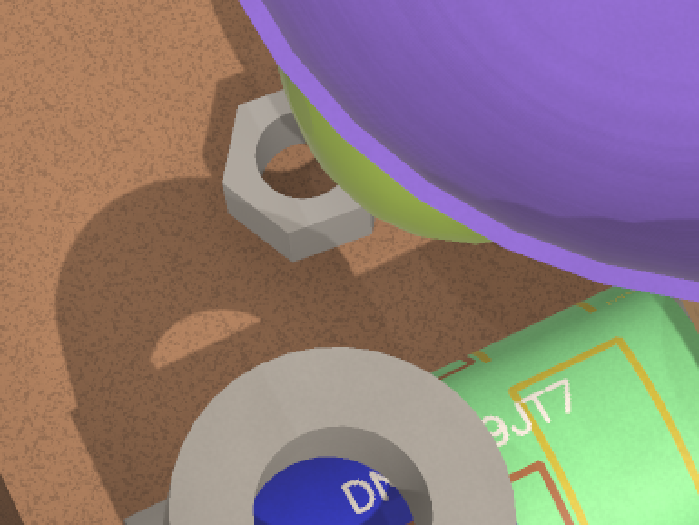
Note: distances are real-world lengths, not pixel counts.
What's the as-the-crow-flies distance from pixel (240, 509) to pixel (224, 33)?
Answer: 0.166 m
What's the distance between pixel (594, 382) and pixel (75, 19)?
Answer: 0.169 m
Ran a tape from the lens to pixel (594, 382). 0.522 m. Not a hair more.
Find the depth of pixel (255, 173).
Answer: 0.592 m
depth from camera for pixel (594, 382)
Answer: 0.522 m
